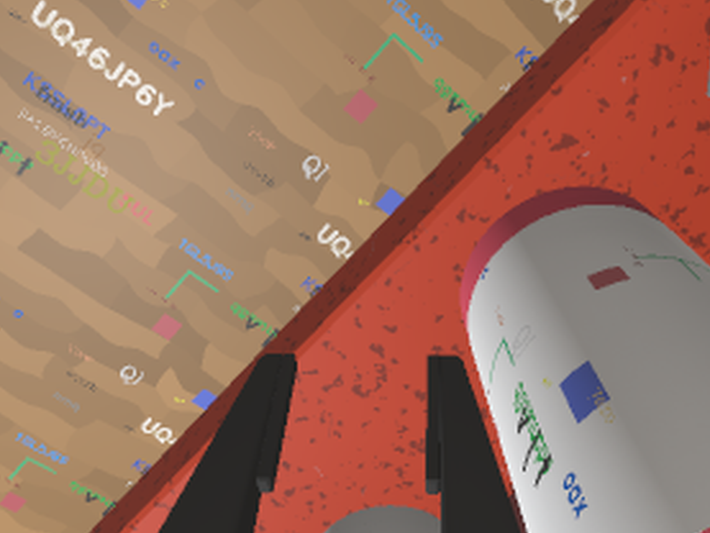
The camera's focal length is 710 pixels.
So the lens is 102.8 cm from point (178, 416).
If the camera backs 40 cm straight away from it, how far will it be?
142.8 cm

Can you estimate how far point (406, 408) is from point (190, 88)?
68 cm

